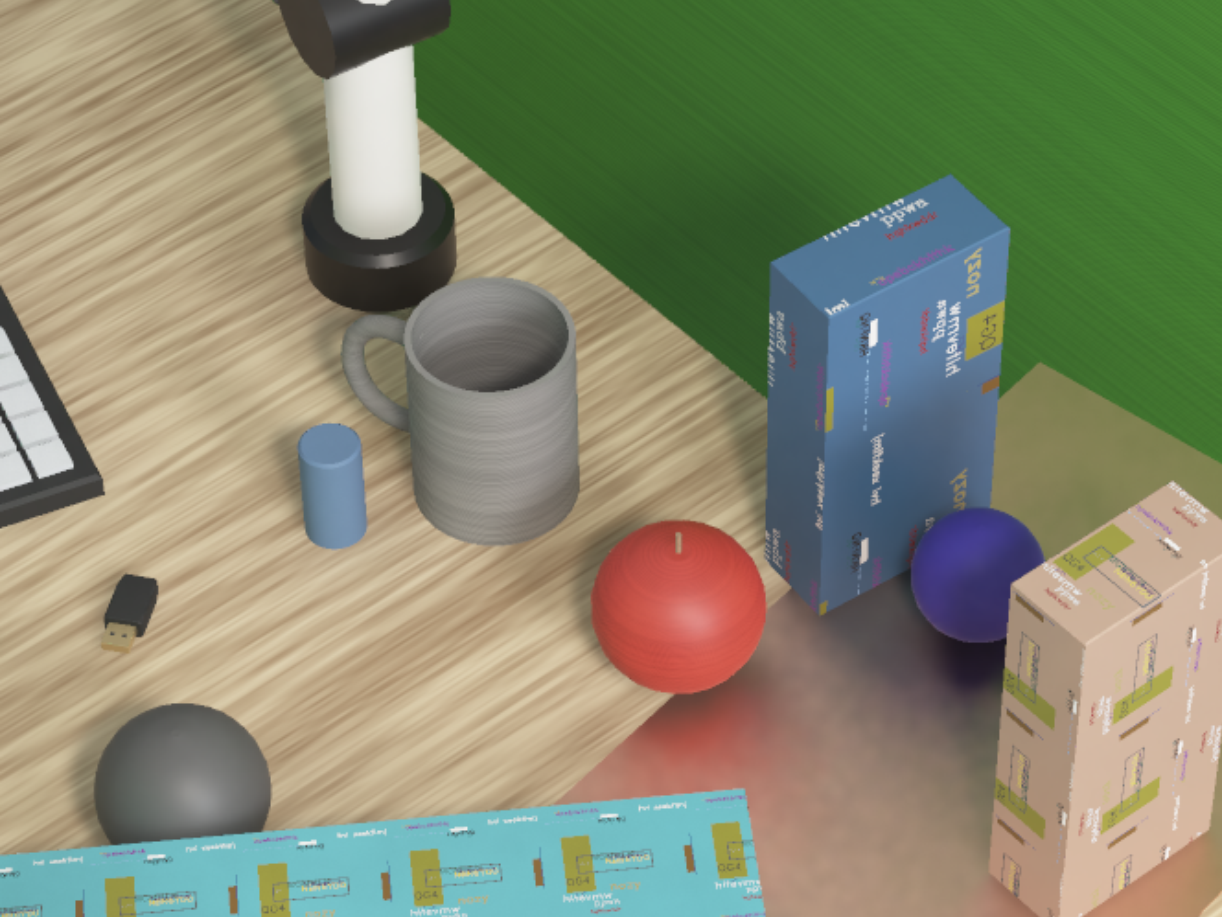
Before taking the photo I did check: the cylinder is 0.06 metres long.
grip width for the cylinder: 0.03 metres
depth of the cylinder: 2.1 metres
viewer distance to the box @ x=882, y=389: 2.02 metres
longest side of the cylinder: 0.06 metres
